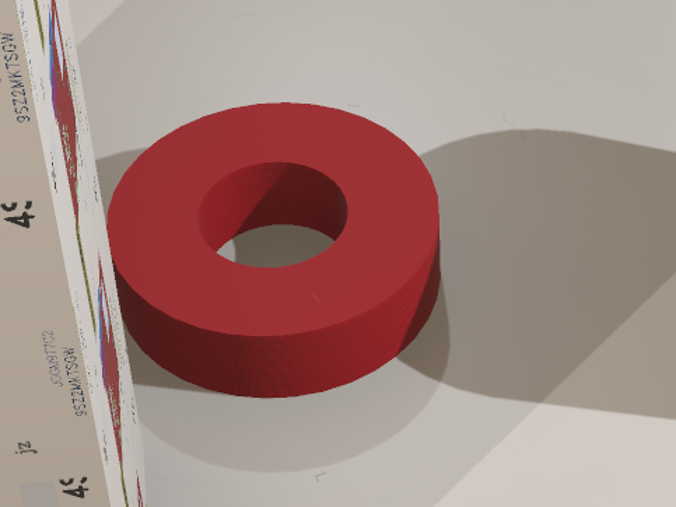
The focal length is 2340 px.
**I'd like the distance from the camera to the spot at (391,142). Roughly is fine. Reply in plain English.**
Its depth is about 20 inches.

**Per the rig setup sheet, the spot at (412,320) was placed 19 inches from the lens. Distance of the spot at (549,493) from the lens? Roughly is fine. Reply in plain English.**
The camera is 18 inches from the spot at (549,493).

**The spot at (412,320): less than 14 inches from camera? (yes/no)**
no

